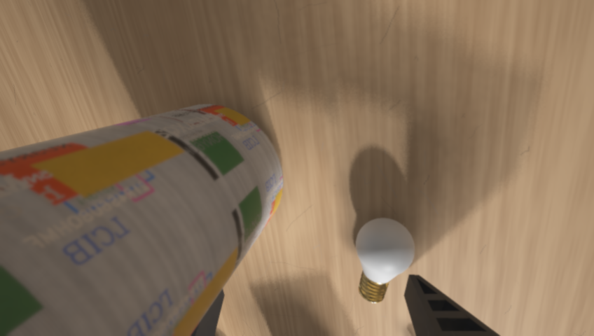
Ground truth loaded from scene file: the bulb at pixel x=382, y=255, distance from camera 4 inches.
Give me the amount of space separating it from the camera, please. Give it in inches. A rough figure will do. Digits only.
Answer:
4
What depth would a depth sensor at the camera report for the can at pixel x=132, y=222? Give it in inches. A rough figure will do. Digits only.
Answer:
2
